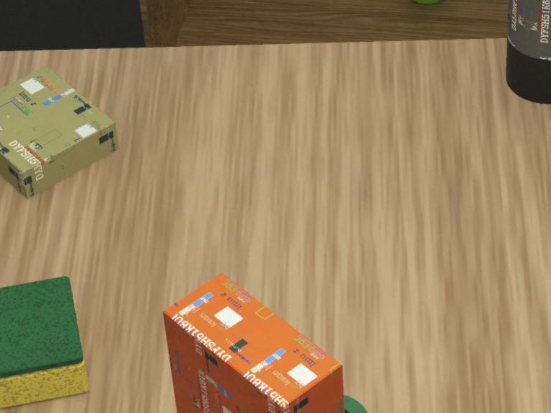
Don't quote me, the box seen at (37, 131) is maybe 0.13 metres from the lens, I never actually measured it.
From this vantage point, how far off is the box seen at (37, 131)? 1.3 metres
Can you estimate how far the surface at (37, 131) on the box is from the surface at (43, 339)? 0.21 metres
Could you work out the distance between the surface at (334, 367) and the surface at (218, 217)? 0.35 metres
